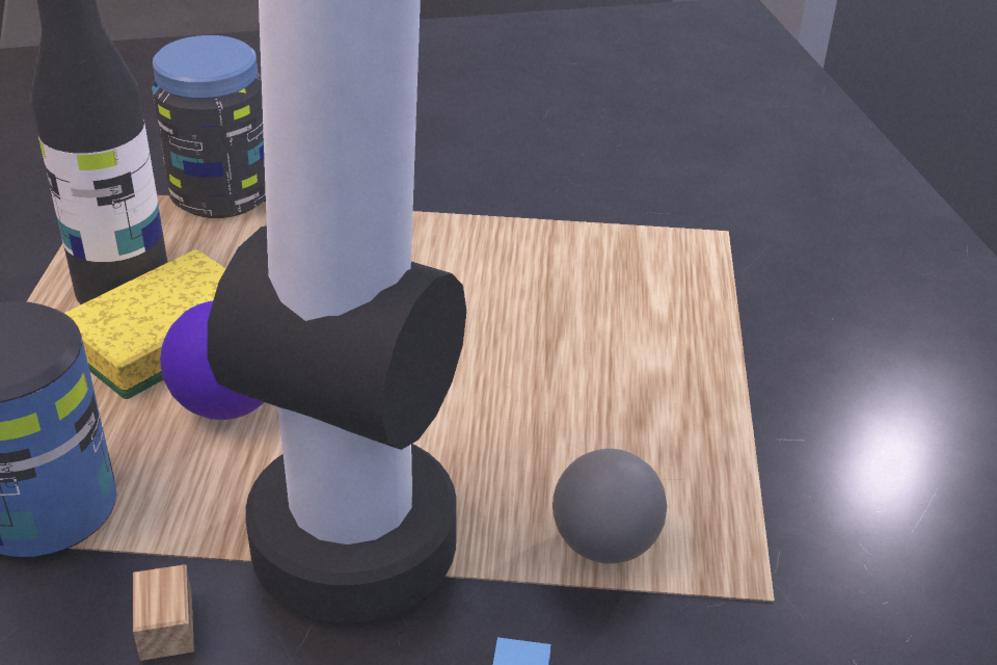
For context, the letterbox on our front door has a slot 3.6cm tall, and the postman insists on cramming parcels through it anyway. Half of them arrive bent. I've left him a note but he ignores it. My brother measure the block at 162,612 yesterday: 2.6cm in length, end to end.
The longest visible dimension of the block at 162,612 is 2.6cm.
